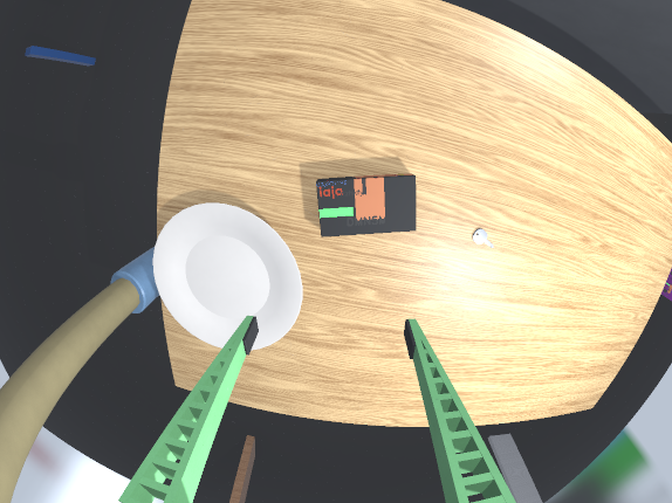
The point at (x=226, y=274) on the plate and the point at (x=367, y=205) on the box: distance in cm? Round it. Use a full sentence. The Euclidean distance from the point at (x=226, y=274) on the plate to the point at (x=367, y=205) on the box measures 25 centimeters.
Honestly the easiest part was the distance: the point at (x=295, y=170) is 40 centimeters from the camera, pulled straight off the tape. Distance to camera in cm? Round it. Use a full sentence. Relative to the camera, the point at (x=295, y=170) sits at a depth of 40 centimeters.
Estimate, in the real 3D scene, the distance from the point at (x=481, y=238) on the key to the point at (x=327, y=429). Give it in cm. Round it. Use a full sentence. As the crow flies, the point at (x=481, y=238) on the key to the point at (x=327, y=429) is 191 centimeters.
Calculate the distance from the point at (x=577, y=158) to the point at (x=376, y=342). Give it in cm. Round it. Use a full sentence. Taking depth into account, the point at (x=577, y=158) and the point at (x=376, y=342) are 48 centimeters apart.
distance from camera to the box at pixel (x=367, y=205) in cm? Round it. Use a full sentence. The z-distance from the camera to the box at pixel (x=367, y=205) is 38 centimeters.
